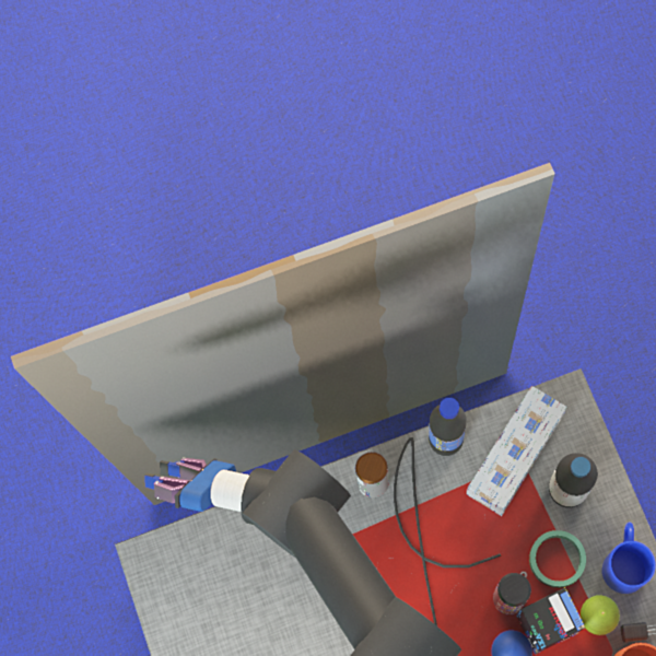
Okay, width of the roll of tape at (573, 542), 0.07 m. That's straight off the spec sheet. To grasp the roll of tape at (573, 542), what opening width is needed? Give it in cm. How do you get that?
Actual size = 7.0 cm (as stated)
Answer: 7.0 cm
